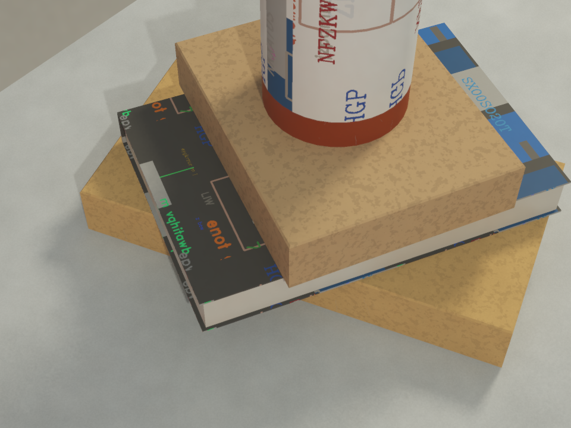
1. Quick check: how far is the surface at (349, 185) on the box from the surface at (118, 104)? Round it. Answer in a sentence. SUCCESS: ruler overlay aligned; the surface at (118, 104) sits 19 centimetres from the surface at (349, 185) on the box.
That's given as 19 centimetres.
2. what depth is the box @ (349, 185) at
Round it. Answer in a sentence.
That's 40 centimetres.
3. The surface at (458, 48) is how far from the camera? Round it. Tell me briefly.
50 centimetres.
